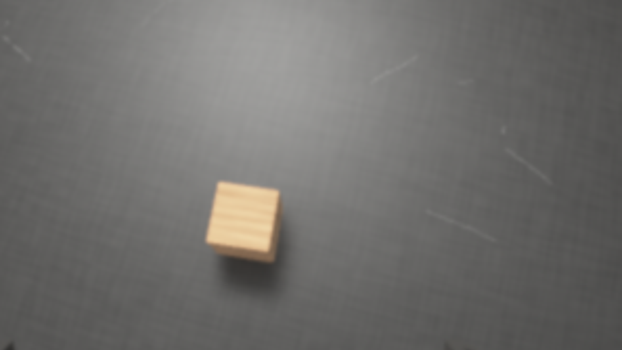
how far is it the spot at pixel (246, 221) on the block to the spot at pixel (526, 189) Around 136 millimetres.
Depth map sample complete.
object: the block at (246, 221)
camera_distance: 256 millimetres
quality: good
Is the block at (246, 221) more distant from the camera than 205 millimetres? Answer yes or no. Yes.
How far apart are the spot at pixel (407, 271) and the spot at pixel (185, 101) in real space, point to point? Around 138 millimetres.
